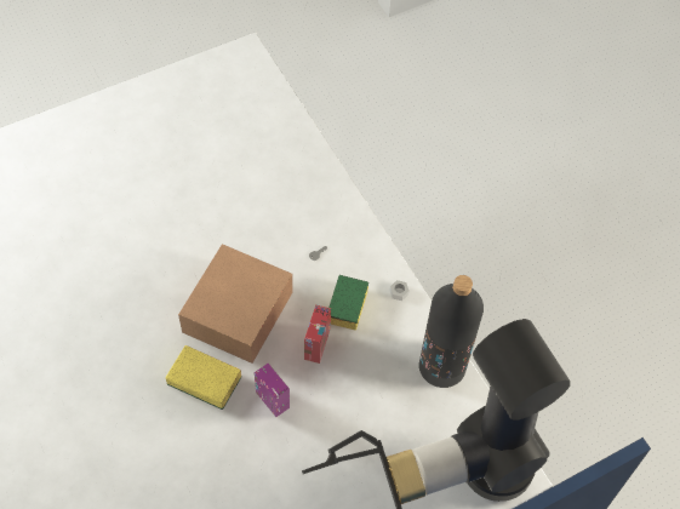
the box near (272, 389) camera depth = 1.9 m
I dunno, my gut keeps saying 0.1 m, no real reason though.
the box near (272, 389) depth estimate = 1.9 m
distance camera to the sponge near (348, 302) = 2.1 m
